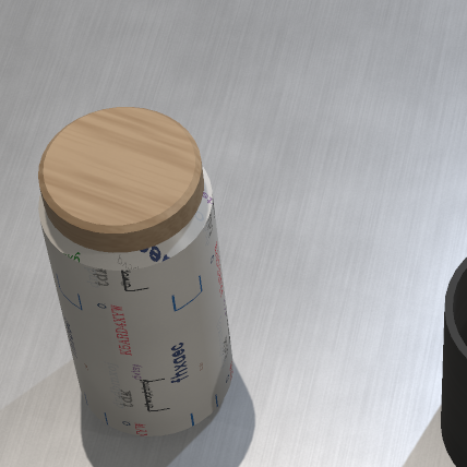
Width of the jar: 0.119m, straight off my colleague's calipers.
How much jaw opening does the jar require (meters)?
I'll go with the given 0.119m.
